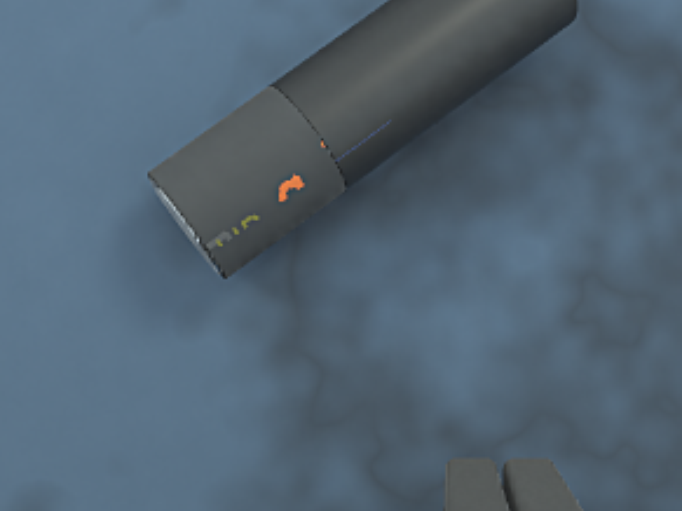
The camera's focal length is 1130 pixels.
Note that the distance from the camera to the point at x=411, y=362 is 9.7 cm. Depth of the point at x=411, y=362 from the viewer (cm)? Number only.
9.7

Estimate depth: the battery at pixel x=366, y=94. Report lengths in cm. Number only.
8.9

